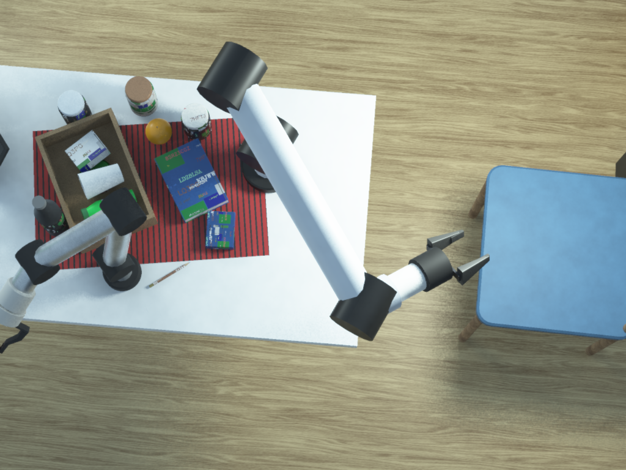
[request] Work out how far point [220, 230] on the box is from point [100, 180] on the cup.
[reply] Approx. 31 centimeters
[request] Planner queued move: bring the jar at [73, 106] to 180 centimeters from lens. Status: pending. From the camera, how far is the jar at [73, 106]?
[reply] Approx. 310 centimeters
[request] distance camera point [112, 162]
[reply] Approx. 319 centimeters
